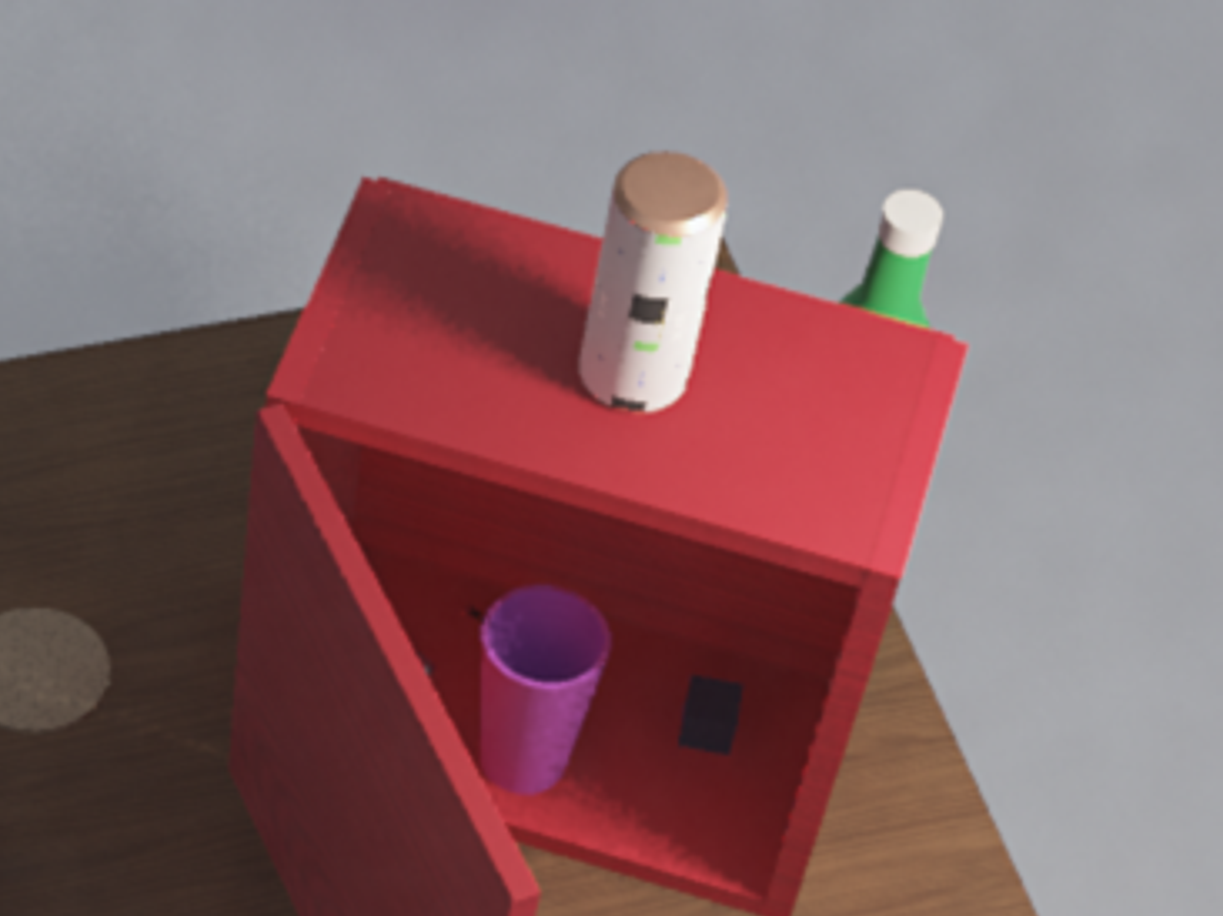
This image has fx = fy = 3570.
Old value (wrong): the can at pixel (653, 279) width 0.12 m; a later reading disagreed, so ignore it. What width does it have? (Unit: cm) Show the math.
Distance: about 167.2 cm
Edge pixels: (601, 270), (702, 293)
Apparent span = sqrt((702 - 601)^2 + (293 - 270)^2) = 104 px
True span = distance * apparent span / focal length = 167.2 * 104 / 3570 = 4.9 cm
